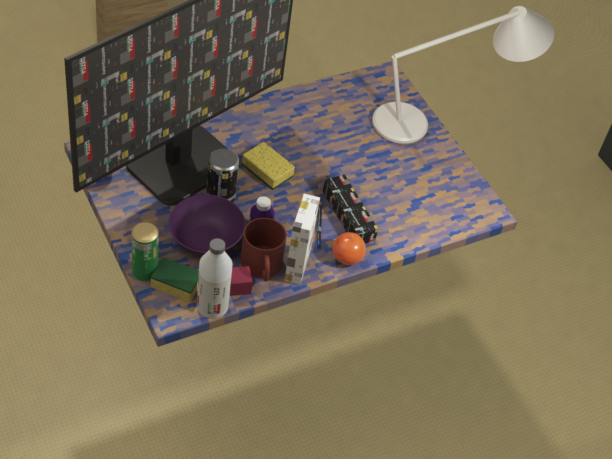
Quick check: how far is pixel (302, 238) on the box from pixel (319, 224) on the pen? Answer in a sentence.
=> The 3D distance between pixel (302, 238) on the box and pixel (319, 224) on the pen comes to 0.22m.
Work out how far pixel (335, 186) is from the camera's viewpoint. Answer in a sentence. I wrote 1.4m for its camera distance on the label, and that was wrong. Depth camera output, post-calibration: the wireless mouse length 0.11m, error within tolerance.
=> Seen from the camera, pixel (335, 186) lies at a depth of 2.45m.
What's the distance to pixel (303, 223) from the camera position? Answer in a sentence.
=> Pixel (303, 223) is at a depth of 2.19m.
